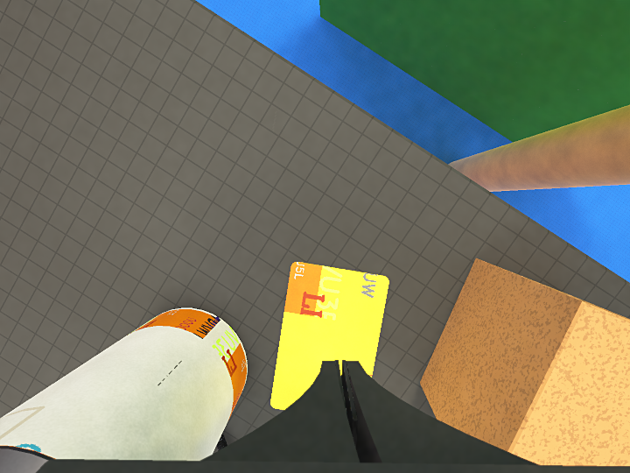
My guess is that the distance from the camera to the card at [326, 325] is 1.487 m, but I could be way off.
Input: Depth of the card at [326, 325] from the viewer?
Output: Approximately 0.2 m.
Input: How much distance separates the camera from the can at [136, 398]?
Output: The depth is 0.117 m.
